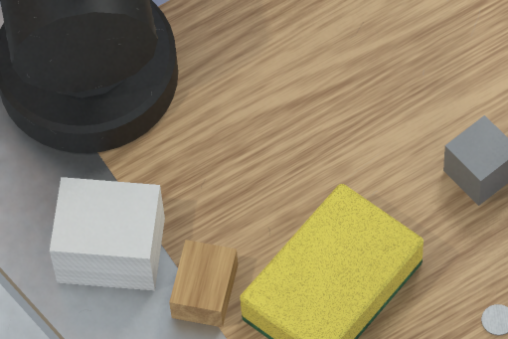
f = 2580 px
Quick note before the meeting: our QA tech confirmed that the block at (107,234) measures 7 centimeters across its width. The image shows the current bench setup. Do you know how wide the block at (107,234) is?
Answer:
The answer is 7 centimeters.
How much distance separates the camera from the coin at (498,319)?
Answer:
The depth is 167 centimeters.
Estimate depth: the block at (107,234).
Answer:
164 centimeters from the camera.
